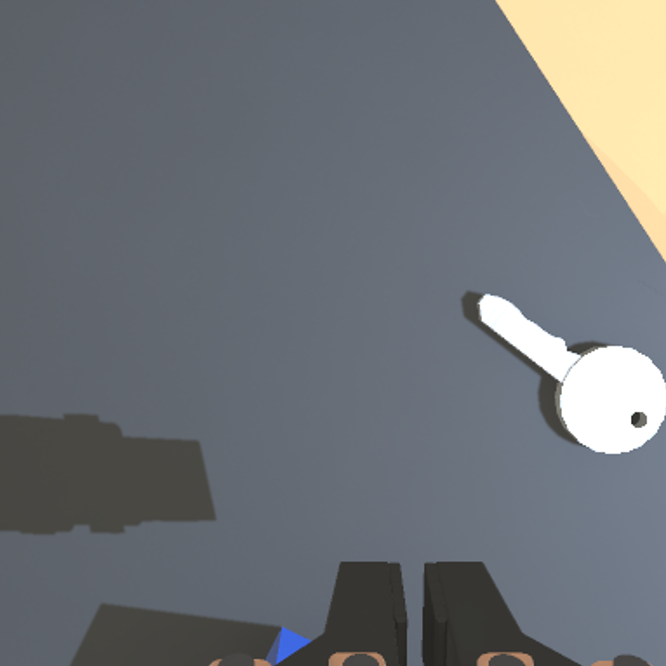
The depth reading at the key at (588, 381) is 14.6 cm.
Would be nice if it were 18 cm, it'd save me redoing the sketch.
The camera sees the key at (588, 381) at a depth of 14.6 cm.
